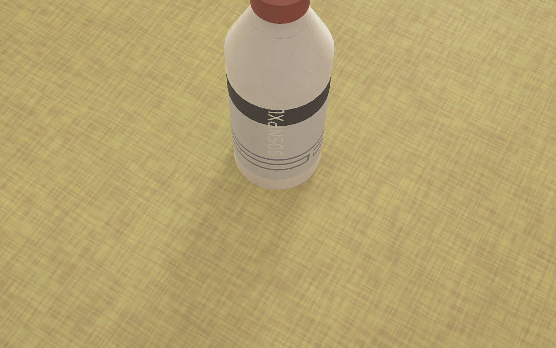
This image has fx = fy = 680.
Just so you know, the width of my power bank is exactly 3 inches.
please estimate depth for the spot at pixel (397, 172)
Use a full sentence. Along the camera's viewing axis, the spot at pixel (397, 172) is 18.5 inches out.
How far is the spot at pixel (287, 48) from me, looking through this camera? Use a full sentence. The range from the camera to the spot at pixel (287, 48) is 13.6 inches.
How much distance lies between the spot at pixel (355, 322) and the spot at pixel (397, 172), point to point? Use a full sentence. Going straight from the spot at pixel (355, 322) to the spot at pixel (397, 172) covers 4.3 inches.
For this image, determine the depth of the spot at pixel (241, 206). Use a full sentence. The depth of the spot at pixel (241, 206) is 18 inches.
